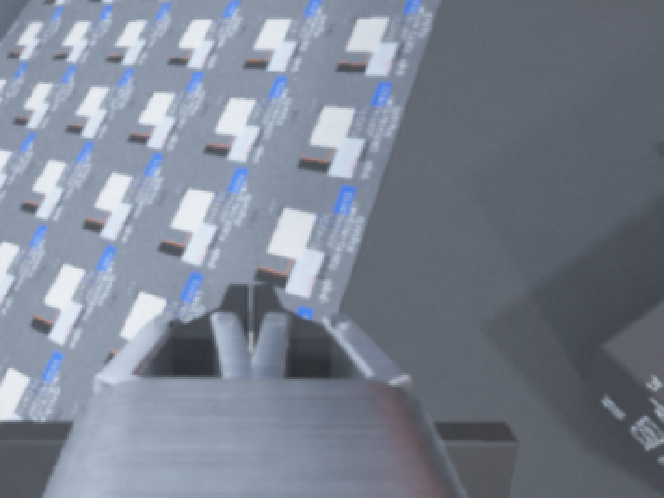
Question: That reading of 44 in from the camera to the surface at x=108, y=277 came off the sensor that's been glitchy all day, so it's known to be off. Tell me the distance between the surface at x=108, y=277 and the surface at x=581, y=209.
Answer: 52.2 in

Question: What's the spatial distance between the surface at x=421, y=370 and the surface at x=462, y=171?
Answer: 3.3 in

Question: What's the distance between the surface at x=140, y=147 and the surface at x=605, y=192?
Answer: 58.1 in

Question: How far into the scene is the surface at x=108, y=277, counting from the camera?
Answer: 53 in

